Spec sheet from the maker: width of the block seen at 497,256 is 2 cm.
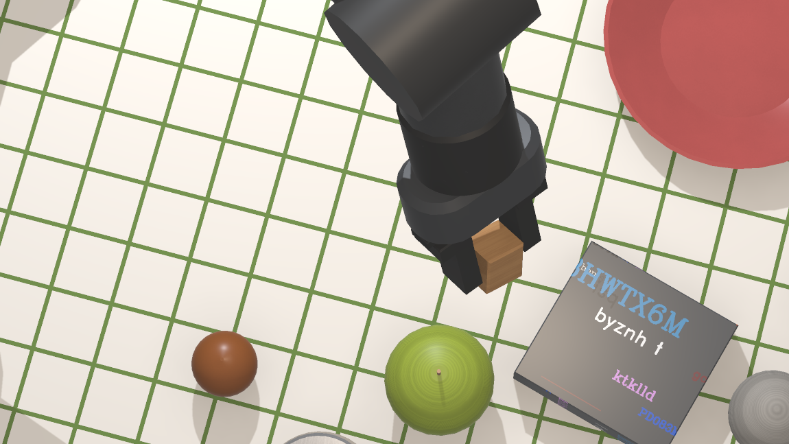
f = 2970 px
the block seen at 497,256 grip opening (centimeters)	2
